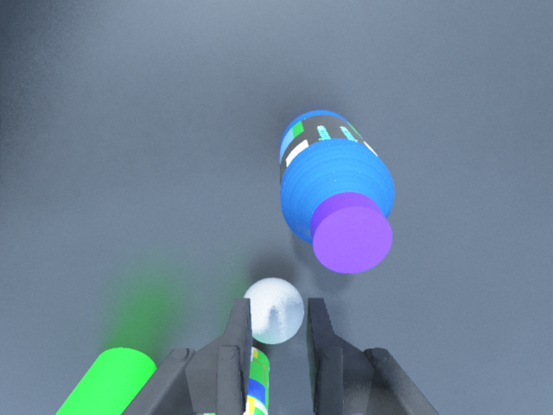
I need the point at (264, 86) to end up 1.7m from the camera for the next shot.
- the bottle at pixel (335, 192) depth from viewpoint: 0.135m.
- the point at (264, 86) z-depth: 0.215m.
